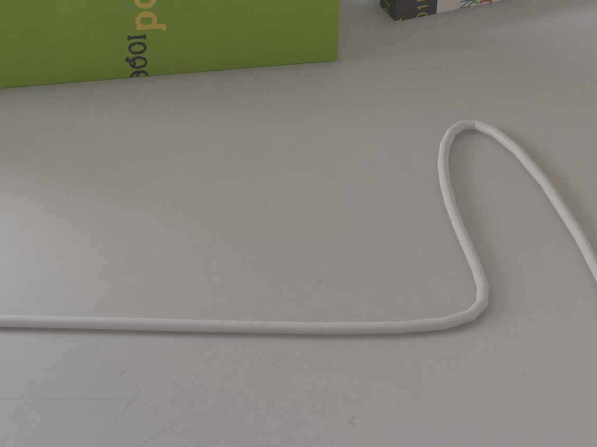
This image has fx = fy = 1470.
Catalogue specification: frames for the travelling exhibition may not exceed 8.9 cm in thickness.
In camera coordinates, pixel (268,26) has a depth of 50.7 cm.
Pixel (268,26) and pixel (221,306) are 13.3 cm apart.
